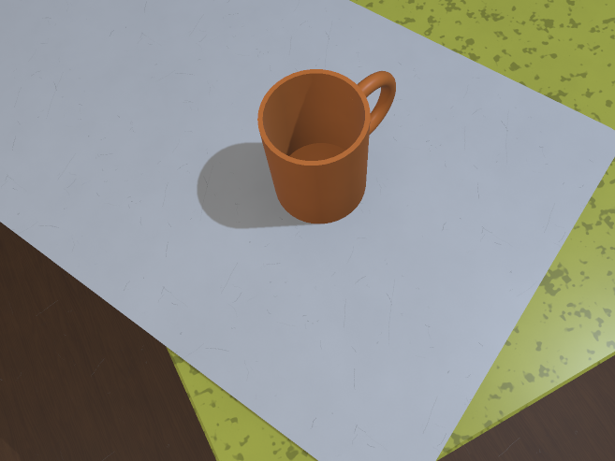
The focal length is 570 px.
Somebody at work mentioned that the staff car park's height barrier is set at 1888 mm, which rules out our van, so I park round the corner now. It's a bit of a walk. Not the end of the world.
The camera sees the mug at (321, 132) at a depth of 409 mm.
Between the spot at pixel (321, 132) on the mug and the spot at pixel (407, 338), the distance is 155 mm.
